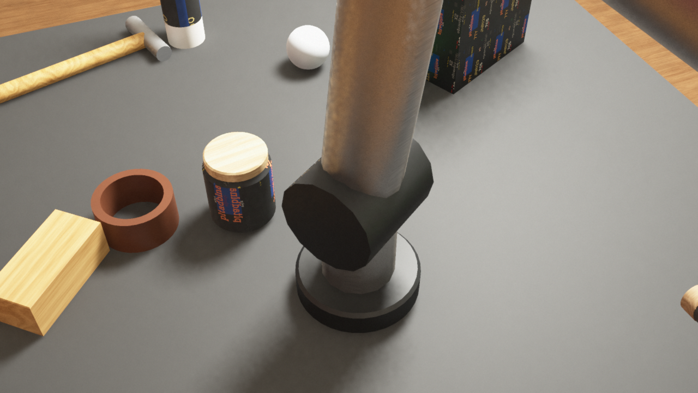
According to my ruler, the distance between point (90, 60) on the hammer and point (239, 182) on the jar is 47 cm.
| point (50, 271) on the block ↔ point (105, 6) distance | 194.4 cm |
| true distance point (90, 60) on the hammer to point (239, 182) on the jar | 47 cm |
